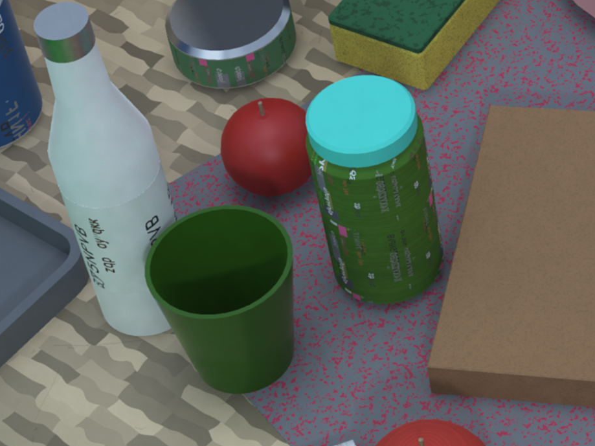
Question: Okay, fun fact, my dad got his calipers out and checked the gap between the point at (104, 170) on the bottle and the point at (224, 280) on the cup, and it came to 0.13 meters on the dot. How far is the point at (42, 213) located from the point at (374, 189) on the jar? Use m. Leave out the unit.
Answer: 0.27

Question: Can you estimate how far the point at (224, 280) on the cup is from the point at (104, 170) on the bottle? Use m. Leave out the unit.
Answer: 0.13

